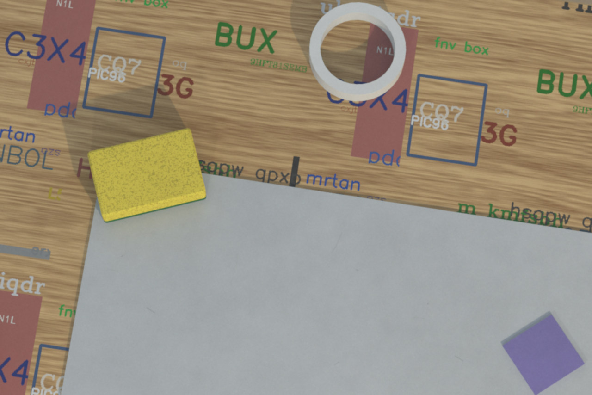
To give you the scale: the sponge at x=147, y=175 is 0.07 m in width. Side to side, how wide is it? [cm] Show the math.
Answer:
Actual size ≈ 7.0 cm (from the question)
There's nothing to calculate: the width is 7.0 cm.
